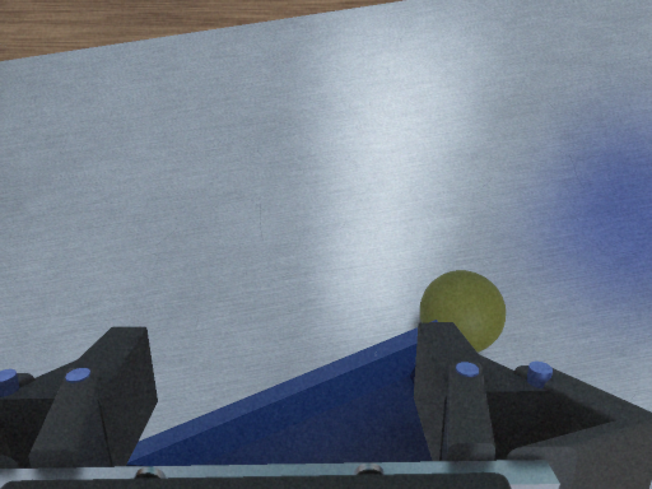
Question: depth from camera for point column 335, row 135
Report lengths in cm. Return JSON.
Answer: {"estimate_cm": 30.9}

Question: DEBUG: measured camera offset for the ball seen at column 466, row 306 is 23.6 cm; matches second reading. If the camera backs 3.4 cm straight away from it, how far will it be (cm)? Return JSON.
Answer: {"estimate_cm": 27}

